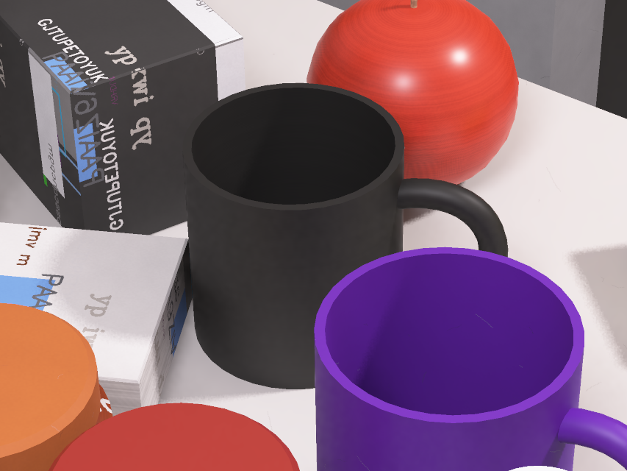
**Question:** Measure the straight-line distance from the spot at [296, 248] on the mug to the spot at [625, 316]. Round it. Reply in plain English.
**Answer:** It's about 0.14m.

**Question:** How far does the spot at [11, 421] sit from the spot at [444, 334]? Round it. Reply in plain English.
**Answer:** Roughly 0.15m in a straight line.

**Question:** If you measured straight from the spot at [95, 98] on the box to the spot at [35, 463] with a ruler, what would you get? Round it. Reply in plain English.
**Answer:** 0.22m

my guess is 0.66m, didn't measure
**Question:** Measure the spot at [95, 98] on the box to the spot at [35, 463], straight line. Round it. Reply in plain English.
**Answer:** ~0.22m

